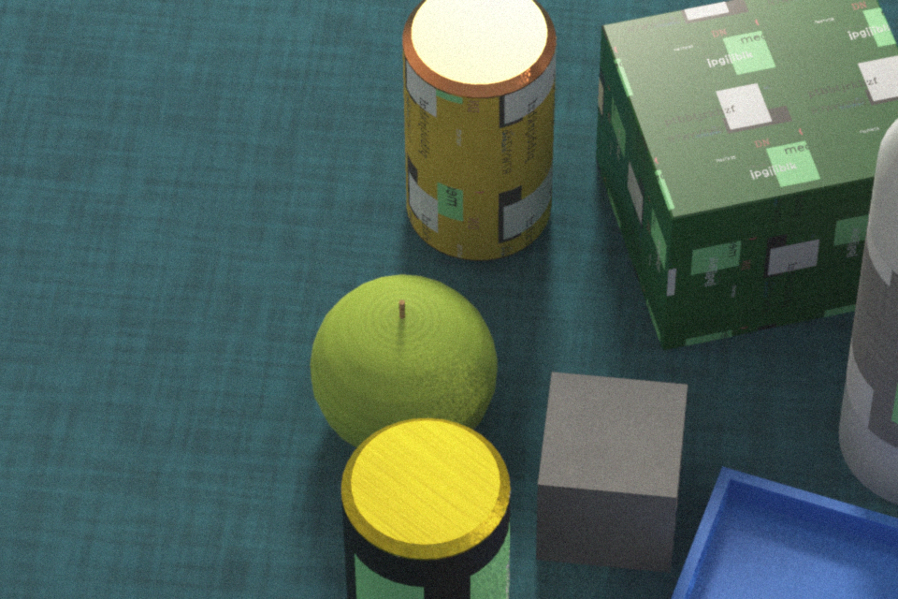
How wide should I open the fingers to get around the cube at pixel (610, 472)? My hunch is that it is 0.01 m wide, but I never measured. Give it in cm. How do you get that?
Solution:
Distance: about 146.5 cm
Edge pixels: (539, 465), (679, 478)
Size in pixels = sqrt((679 - 539)^2 + (478 - 465)^2) = 141 px
Focal length: about 3550 px
Physical size = distance * size in pixels / focal length = 146.5 * 141 / 3550 = 5.8 cm
